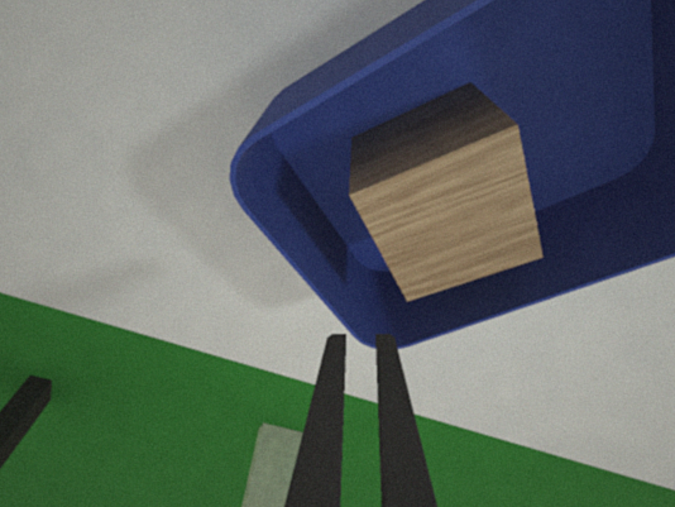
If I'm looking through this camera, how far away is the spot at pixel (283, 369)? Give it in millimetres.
306
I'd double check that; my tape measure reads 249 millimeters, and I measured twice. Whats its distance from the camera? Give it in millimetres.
249
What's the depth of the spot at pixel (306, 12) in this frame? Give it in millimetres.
121
